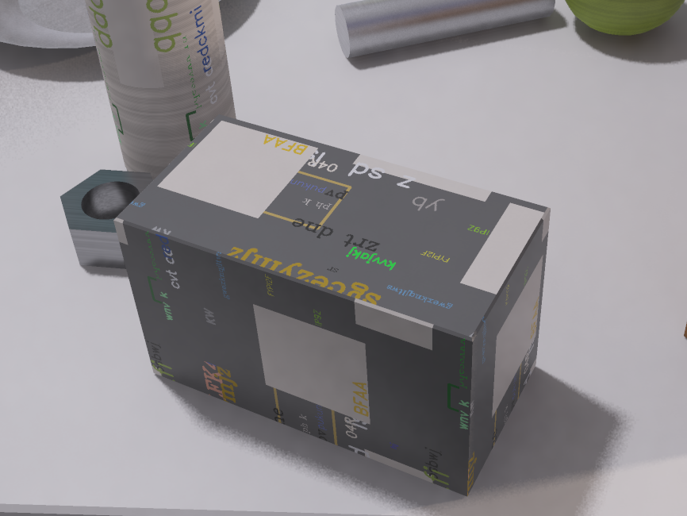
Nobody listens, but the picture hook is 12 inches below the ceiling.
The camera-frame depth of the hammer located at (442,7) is 21.8 inches.
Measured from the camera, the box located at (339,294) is 13 inches away.
